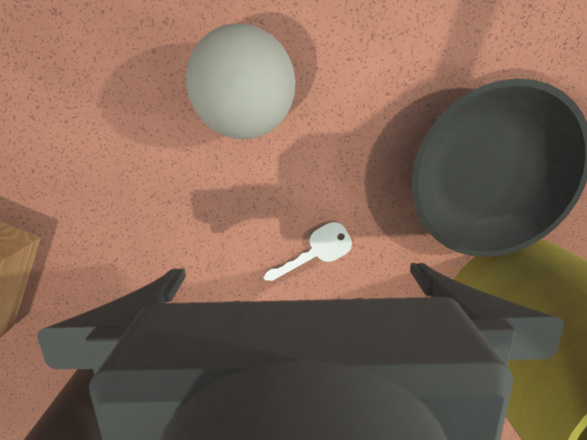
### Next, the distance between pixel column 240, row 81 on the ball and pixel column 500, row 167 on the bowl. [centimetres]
13.2 cm

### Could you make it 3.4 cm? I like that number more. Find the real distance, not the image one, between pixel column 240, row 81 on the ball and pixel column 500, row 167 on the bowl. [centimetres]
13.2 cm

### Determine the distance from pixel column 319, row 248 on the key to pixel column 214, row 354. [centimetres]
11.7 cm

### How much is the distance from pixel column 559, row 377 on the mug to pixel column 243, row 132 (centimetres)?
14.3 cm

